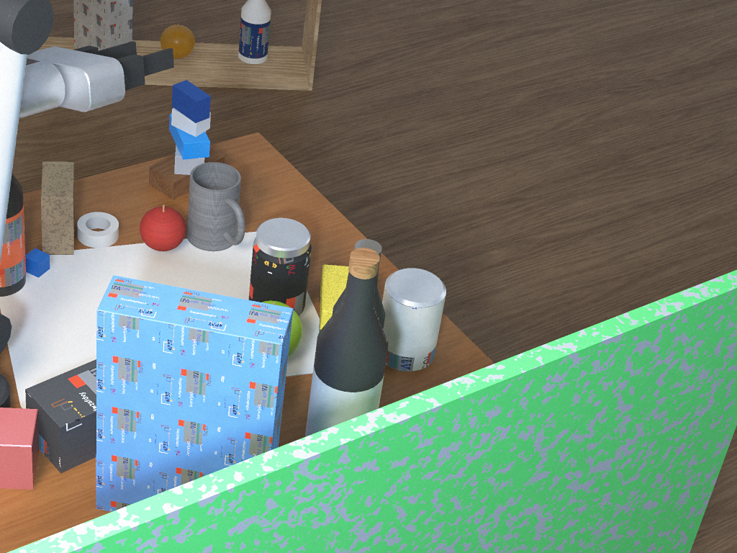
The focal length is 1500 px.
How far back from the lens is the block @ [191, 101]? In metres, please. 2 metres
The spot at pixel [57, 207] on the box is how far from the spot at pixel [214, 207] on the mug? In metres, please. 0.2 metres
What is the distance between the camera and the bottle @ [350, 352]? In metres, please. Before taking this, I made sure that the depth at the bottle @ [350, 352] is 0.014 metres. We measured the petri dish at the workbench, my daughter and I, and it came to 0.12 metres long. I think there's been a mix-up: it looks like 1.55 metres, not 0.014 metres.
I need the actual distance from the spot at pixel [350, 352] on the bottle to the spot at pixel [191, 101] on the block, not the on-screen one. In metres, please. 0.59 metres
